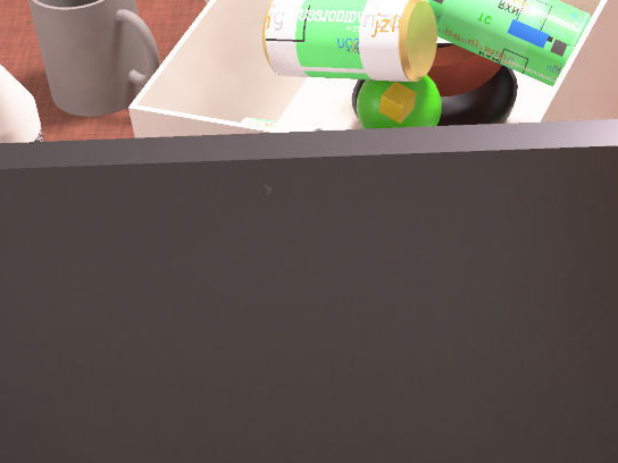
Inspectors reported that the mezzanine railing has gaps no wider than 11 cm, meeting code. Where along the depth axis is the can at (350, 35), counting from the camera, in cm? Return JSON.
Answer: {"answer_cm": 176.7}
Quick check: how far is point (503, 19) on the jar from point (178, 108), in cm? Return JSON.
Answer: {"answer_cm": 26.2}
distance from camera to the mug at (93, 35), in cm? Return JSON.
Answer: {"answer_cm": 195.8}
